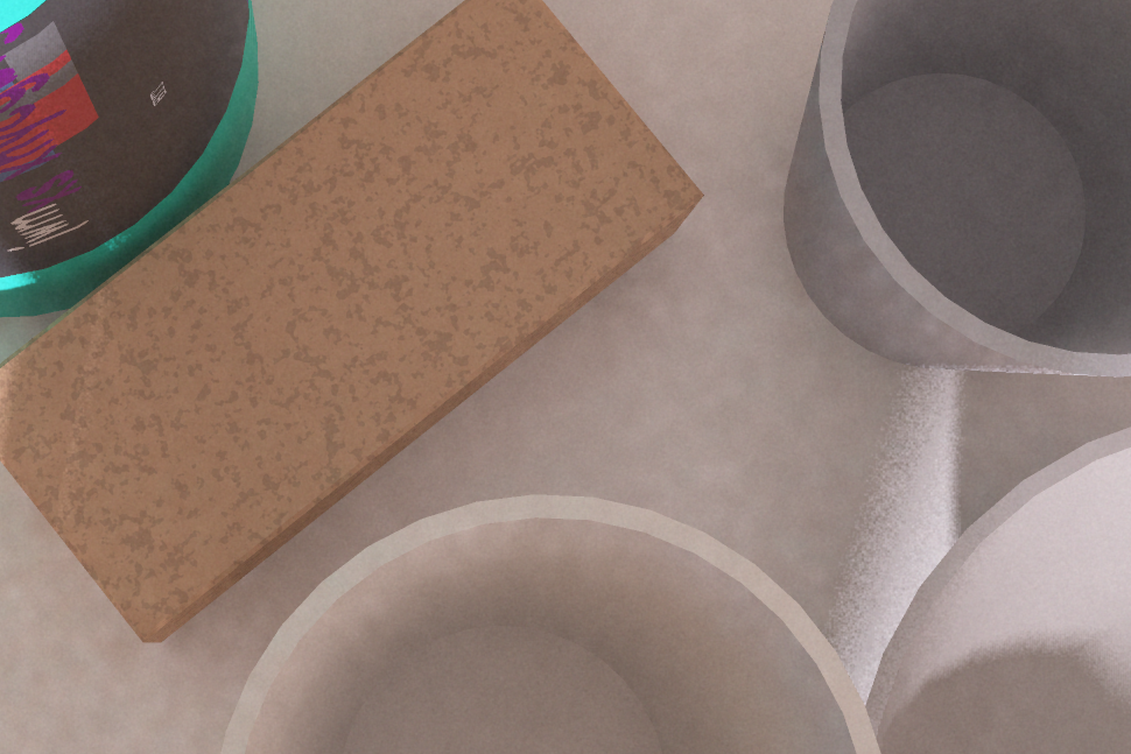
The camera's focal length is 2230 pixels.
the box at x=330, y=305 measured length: 11.3 centimeters
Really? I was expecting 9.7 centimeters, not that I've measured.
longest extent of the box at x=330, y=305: 11.3 centimeters
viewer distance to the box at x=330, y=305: 35 centimeters
